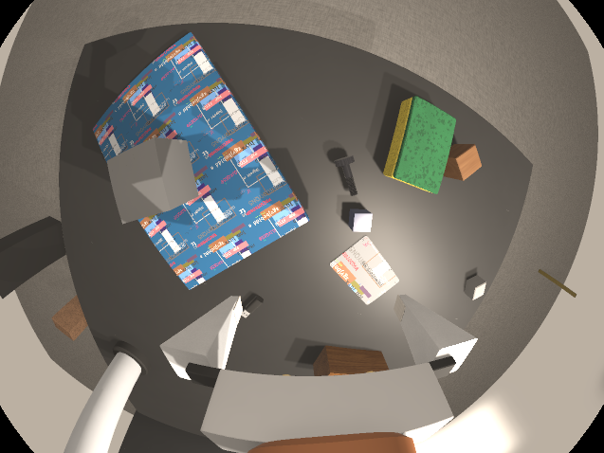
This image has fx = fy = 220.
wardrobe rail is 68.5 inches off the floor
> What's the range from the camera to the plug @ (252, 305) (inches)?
9.7
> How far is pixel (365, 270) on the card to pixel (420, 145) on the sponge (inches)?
6
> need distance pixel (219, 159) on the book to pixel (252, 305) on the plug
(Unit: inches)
6.7
